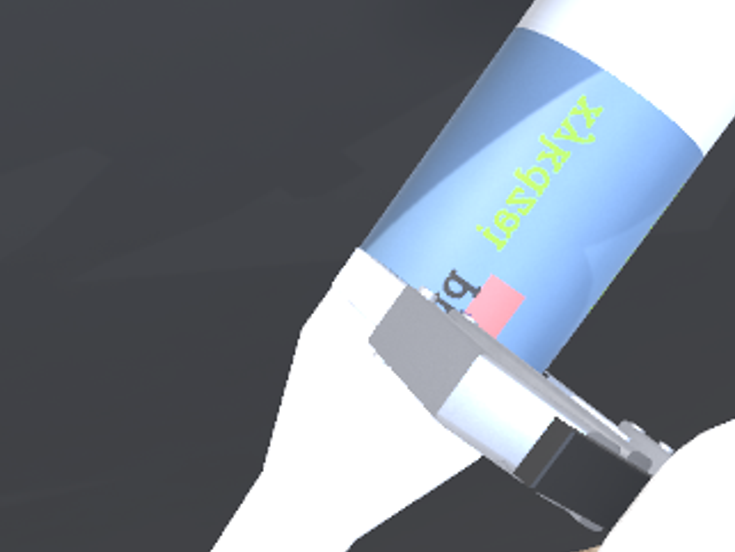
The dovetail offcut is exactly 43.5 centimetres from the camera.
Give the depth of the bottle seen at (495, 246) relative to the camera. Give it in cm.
30.9
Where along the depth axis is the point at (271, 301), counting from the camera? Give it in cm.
51.8
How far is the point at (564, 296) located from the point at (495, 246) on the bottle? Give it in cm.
2.3
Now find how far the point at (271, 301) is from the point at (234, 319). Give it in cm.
1.9
